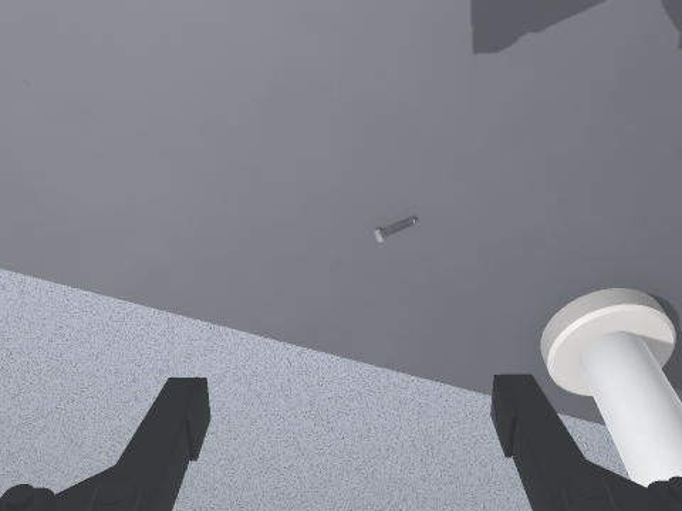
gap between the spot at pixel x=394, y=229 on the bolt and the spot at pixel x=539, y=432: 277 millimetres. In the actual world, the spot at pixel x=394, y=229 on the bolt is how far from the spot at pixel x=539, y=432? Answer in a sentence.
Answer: I get 277 millimetres.
